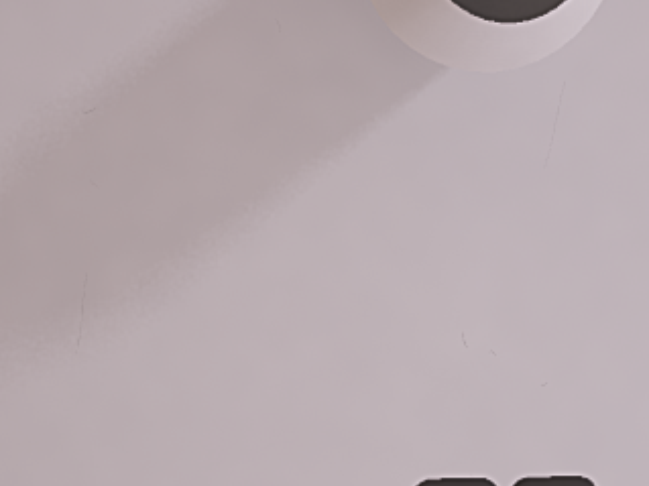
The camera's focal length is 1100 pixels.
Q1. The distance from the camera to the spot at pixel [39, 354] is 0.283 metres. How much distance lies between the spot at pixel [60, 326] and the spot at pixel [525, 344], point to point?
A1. 0.116 metres

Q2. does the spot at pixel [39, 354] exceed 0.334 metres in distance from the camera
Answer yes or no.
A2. no

